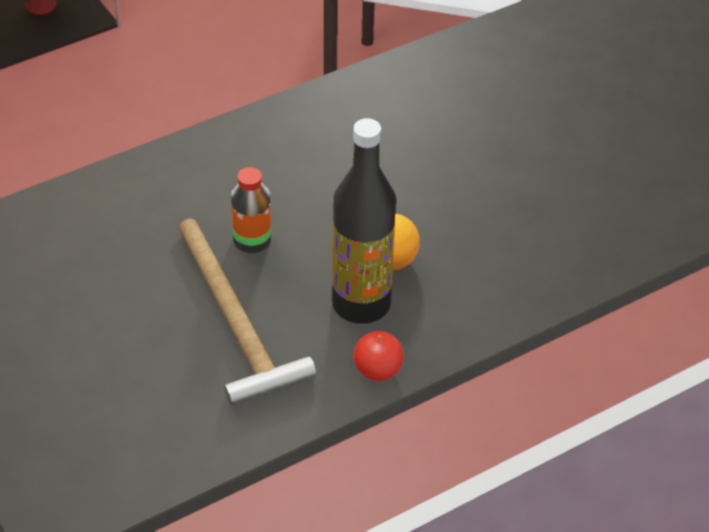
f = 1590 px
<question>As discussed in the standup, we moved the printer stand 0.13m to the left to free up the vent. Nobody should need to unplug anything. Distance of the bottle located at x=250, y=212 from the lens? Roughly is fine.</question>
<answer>Somewhere near 2m.</answer>
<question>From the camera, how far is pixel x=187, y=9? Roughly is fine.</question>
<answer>Pixel x=187, y=9 sits about 3.7m away.</answer>
